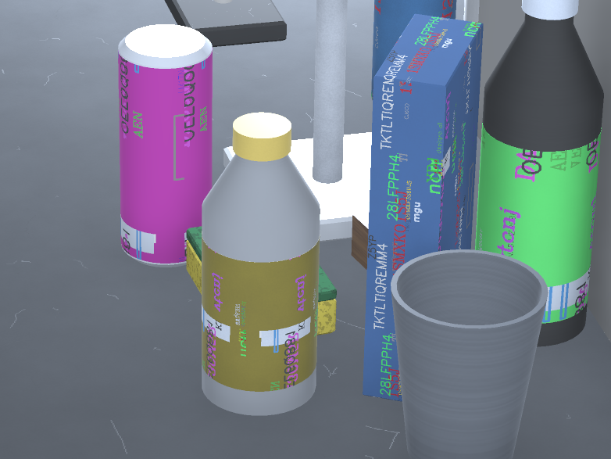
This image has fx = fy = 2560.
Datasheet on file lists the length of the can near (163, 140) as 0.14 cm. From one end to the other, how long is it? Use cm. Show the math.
0.14 cm can't be right, so I'll go by the picture.
Distance ≈ 146.6 cm
Opposite edges: (165, 24), (165, 267)
Size in the image = 267 − 24 = 243 px
True size = distance × size in the image / focal length = 146.6 × 243 / 2560 = 13.9 cm
